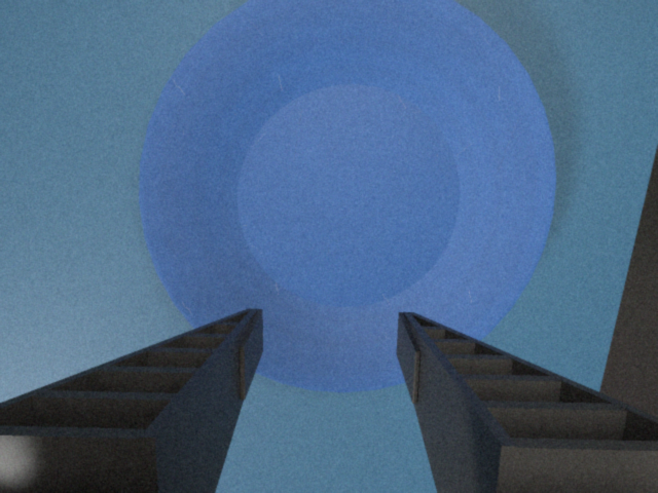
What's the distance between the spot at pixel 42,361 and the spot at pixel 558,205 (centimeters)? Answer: ~36.6 centimeters
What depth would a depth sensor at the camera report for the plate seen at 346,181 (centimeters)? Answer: ~27.8 centimeters
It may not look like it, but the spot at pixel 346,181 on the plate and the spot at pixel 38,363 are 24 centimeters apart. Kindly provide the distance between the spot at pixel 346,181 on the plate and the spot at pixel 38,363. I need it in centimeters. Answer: 24 centimeters
